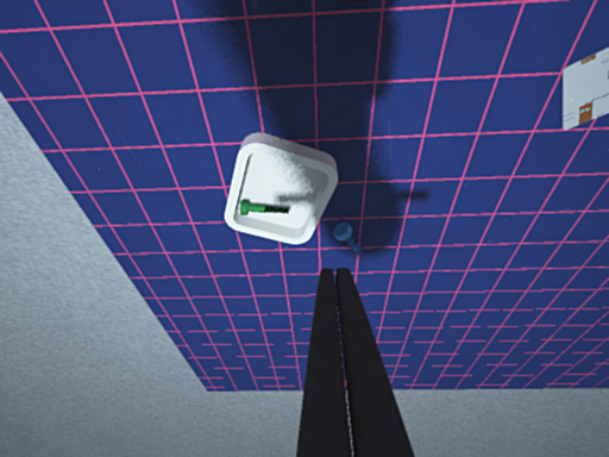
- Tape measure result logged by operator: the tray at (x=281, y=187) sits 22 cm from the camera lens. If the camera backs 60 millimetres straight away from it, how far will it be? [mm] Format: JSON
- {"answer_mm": 280}
